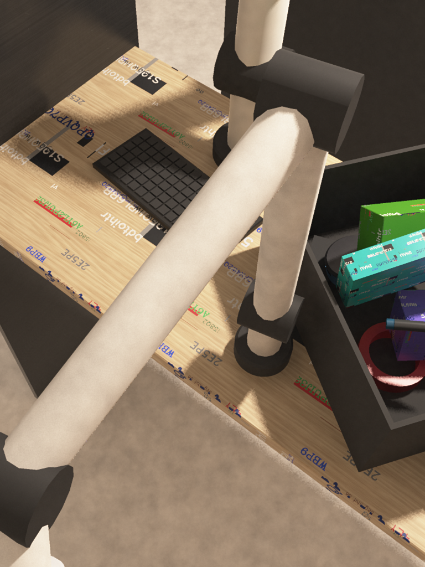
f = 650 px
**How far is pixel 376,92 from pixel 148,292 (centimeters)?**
116.4 cm

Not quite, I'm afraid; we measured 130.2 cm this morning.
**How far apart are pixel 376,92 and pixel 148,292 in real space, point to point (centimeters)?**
130.2 cm

